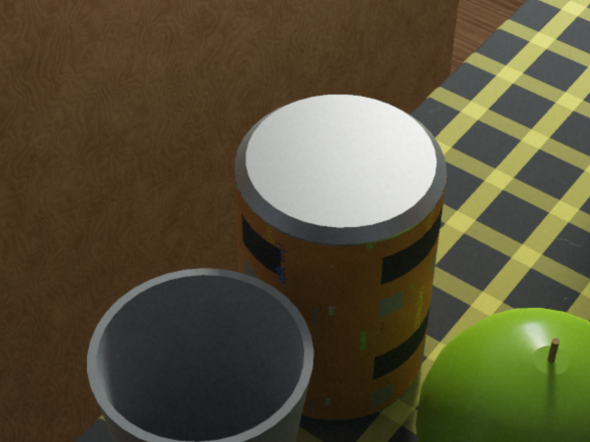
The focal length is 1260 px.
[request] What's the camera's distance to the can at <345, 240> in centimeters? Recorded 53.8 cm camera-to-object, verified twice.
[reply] 53.8
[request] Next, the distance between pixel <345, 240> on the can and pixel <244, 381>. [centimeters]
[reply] 10
